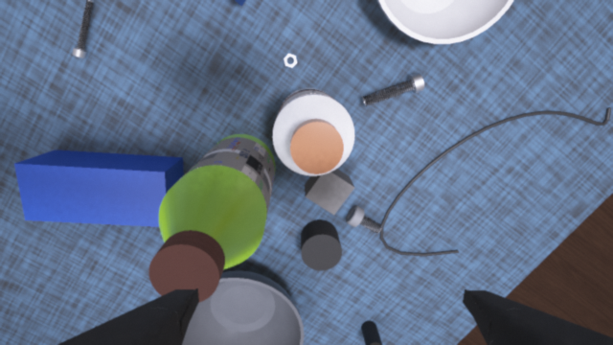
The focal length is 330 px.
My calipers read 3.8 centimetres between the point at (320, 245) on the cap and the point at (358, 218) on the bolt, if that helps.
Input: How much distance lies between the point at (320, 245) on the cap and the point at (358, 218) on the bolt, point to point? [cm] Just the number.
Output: 3.8
